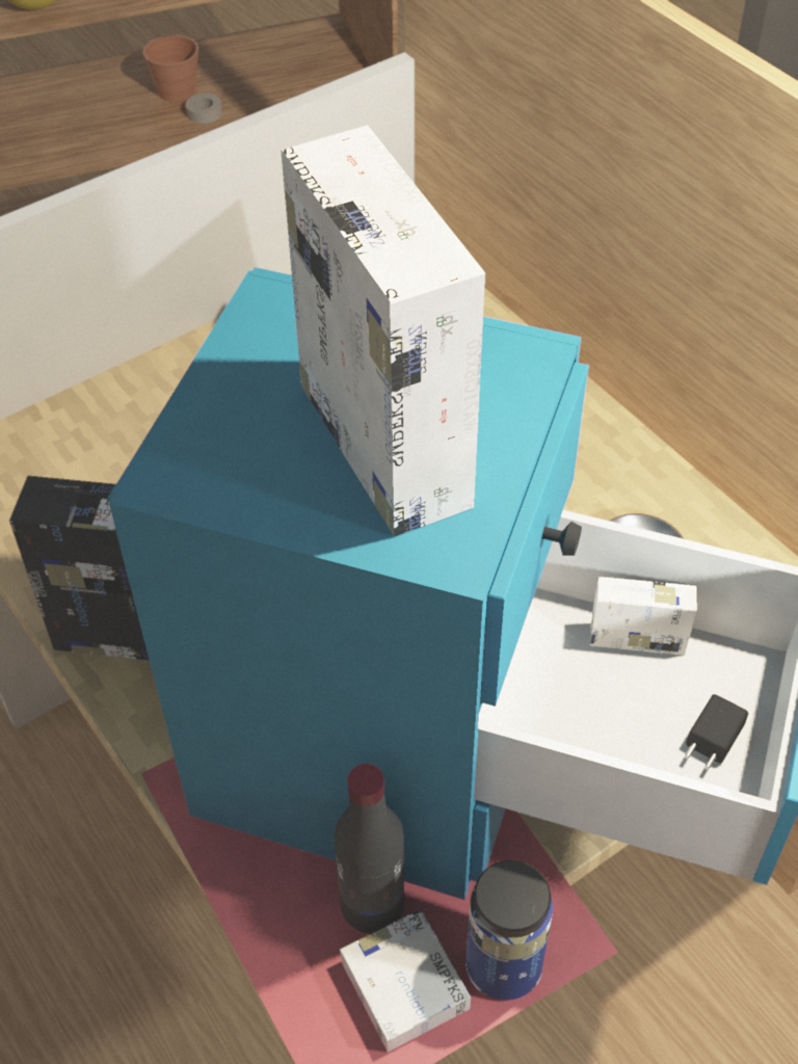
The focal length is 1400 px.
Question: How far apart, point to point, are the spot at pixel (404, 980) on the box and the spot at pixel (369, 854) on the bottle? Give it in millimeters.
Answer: About 139 mm.

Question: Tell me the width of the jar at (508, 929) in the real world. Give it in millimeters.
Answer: Maybe 66 mm.

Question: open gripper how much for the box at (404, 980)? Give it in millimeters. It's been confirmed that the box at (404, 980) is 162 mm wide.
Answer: From what you told me, 162 mm.

